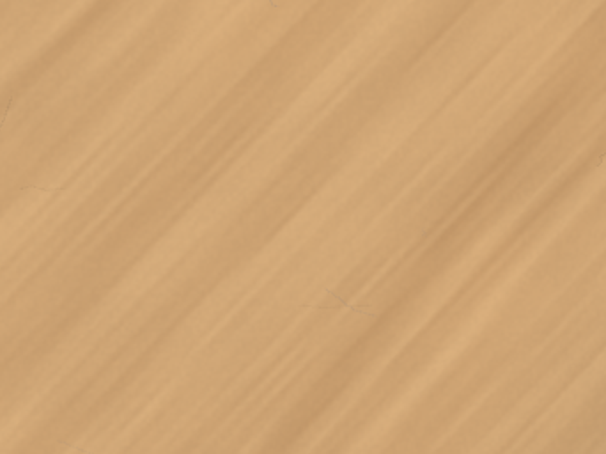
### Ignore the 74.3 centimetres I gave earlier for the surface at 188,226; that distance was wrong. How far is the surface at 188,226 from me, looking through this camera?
58.9 centimetres

